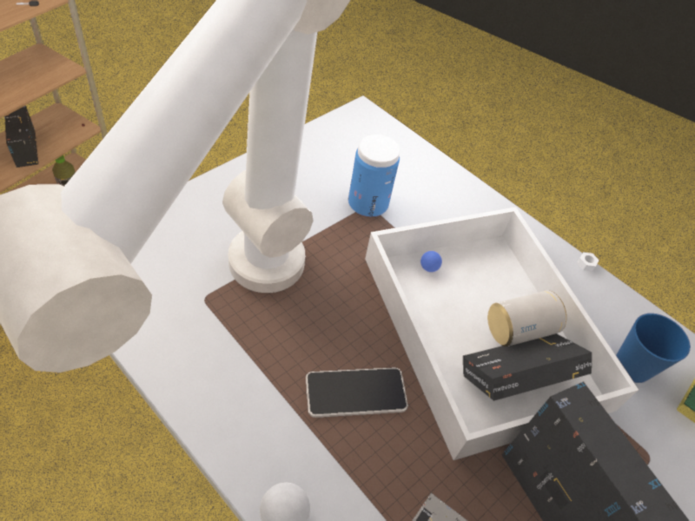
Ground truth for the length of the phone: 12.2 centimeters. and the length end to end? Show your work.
Physical span ≈ 12.2 cm (given)
Answer: 12.2 cm
